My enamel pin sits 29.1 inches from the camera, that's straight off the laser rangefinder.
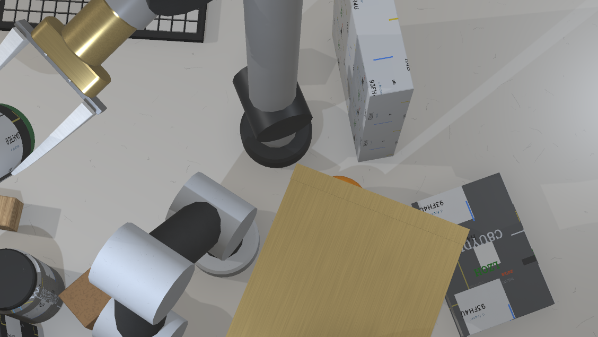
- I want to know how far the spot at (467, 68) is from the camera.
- about 54.4 inches
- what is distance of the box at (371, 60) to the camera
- about 42.8 inches
